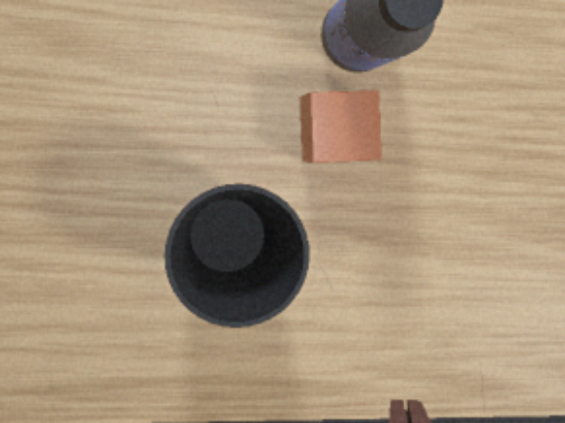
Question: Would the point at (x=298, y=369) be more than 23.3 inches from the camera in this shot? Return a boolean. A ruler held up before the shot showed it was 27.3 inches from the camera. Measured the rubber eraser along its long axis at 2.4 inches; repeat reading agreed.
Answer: true

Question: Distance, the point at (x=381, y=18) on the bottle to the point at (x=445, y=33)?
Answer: Straight line: 7 inches.

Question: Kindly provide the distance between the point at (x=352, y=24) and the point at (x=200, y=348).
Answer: Straight line: 12.6 inches.

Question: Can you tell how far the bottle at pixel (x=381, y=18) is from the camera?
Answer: 20.8 inches.

